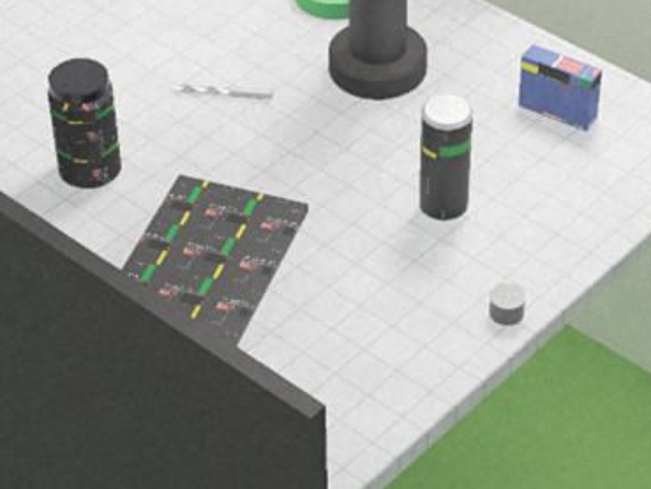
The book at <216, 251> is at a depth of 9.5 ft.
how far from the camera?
9.5 ft
